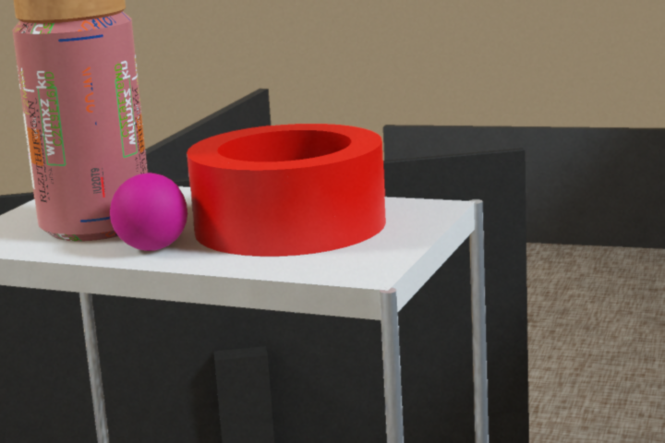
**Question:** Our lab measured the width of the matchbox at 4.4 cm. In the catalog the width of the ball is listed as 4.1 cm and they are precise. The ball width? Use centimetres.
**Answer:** 4.1 cm wide.

